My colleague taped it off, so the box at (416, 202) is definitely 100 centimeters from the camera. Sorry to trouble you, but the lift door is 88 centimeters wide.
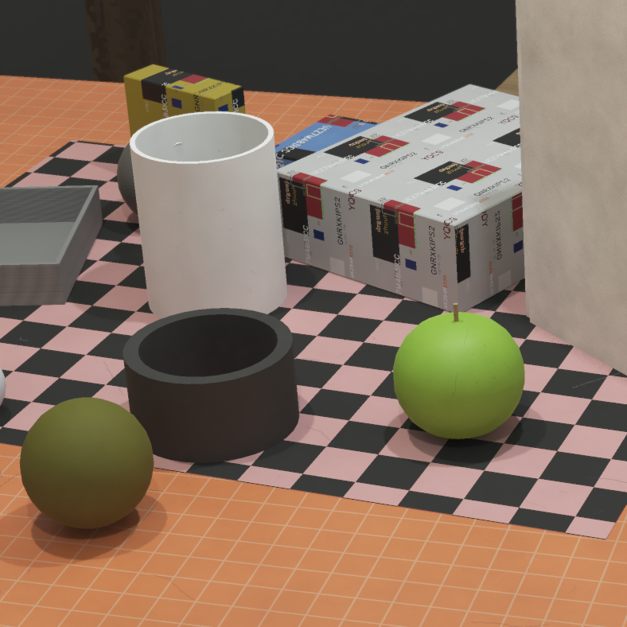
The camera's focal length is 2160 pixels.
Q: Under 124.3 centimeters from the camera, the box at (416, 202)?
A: Yes.
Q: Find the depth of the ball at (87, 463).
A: 80.6 centimeters.
